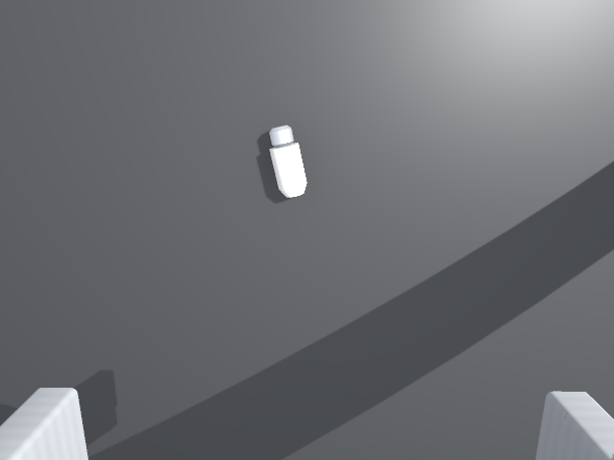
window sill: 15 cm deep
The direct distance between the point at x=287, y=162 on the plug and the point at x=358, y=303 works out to 13.7 cm.
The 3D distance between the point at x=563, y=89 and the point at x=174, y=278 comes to 33.2 cm.
